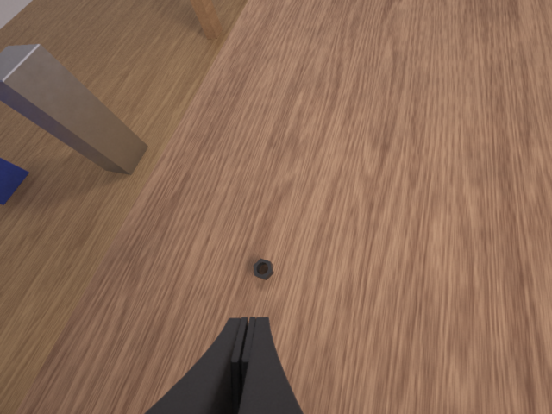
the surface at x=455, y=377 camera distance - 19.4 cm
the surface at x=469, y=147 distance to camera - 27.5 cm
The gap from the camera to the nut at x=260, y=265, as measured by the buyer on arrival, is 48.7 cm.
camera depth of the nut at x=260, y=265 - 48.7 cm
